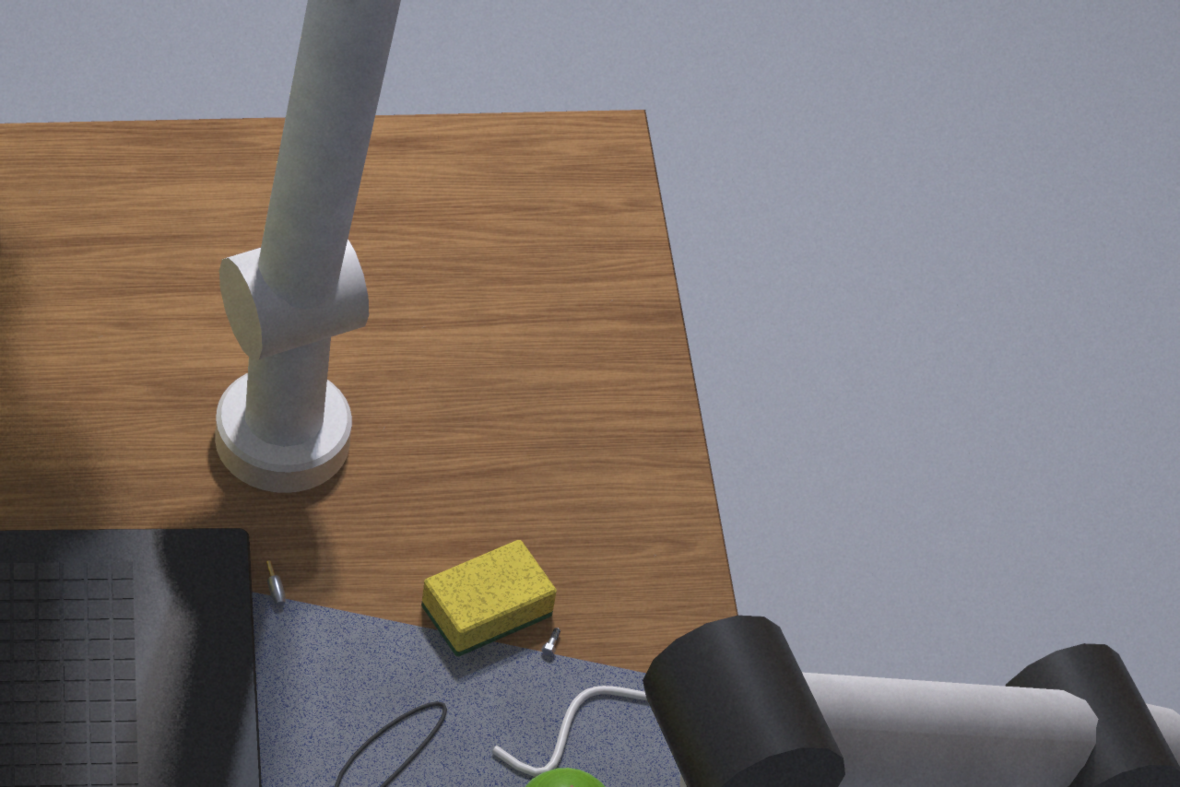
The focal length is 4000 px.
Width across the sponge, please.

My estimate is 0.07 m.

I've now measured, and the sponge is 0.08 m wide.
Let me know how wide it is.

0.08 m

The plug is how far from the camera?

It's 3.81 m away.

